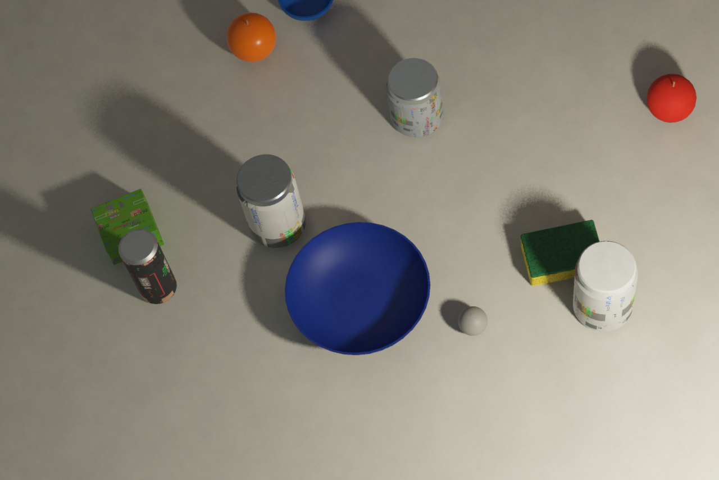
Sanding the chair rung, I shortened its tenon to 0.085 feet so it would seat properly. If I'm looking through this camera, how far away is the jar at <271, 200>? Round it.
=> Around 7 feet
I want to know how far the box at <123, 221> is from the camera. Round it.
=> Around 7 feet
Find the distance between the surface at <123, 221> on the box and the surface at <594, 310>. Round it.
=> Around 2 feet
